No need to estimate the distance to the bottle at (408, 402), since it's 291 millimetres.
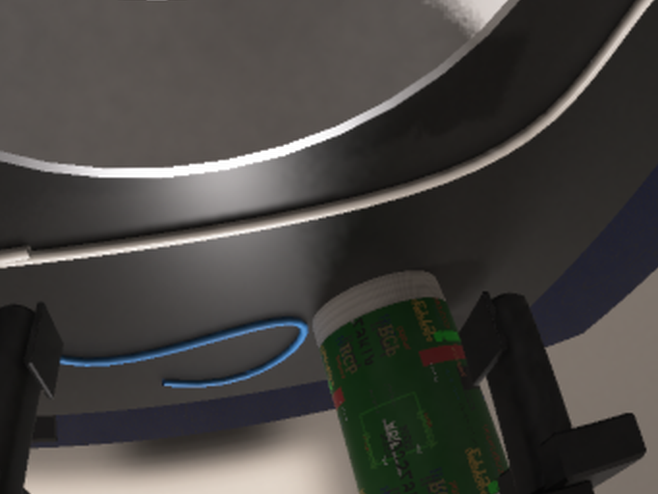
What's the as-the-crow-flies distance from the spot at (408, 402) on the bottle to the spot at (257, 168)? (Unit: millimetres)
161 millimetres.

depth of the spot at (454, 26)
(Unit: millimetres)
141 millimetres.

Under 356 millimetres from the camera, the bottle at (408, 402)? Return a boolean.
True

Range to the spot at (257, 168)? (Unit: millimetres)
210 millimetres.

